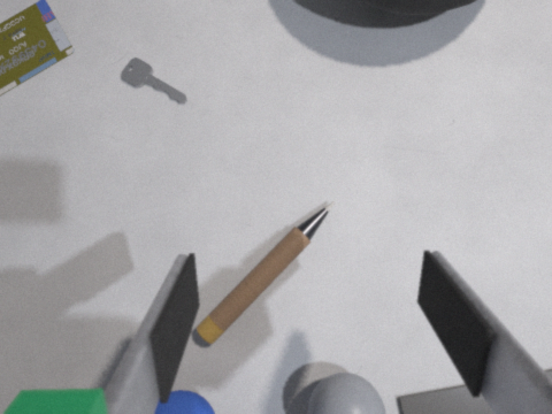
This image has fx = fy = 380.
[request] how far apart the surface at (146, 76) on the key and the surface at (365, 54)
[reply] 15.1 cm.
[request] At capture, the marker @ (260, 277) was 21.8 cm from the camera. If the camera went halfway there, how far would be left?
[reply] 10.9 cm.
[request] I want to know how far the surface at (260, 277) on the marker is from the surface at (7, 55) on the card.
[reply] 24.7 cm.
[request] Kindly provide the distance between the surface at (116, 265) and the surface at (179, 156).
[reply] 8 cm.
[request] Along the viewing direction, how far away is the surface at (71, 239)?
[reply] 24.8 cm.
